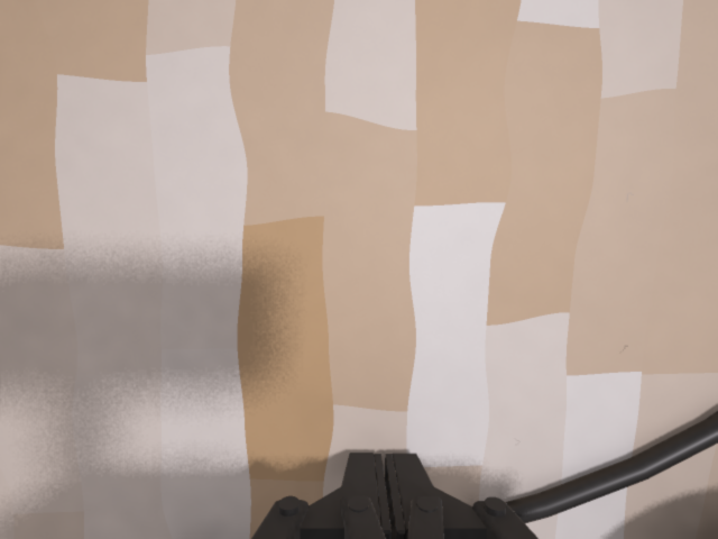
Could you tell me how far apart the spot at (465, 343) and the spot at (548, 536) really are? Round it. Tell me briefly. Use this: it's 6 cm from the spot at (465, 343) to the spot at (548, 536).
6 cm

